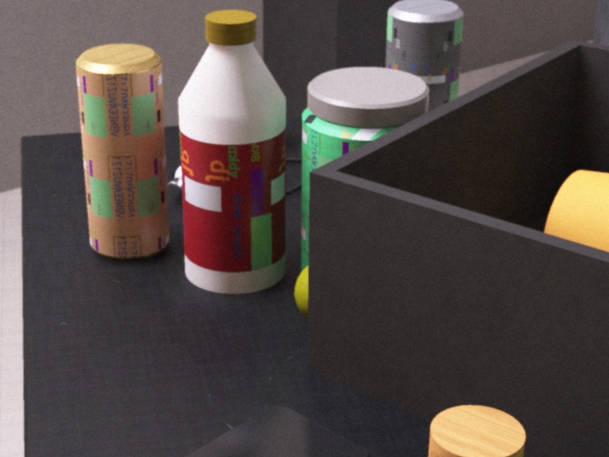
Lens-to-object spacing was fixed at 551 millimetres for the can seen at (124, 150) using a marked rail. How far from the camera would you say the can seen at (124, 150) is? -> 551 millimetres
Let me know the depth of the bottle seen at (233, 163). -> roughly 522 millimetres
